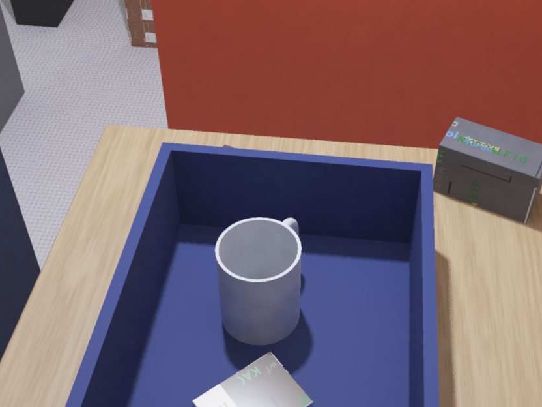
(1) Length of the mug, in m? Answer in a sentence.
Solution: Along its longest axis, the mug measures 0.131 m.
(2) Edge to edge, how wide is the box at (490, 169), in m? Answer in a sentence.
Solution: In reality, the box at (490, 169) is 0.129 m wide.
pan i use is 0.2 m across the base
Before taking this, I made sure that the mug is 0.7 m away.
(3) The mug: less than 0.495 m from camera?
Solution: no
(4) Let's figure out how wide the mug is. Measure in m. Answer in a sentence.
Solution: The mug measures 0.074 m across.
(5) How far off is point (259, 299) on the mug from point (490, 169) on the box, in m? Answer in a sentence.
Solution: Going straight from point (490, 169) on the box to point (259, 299) on the mug covers 0.313 m.
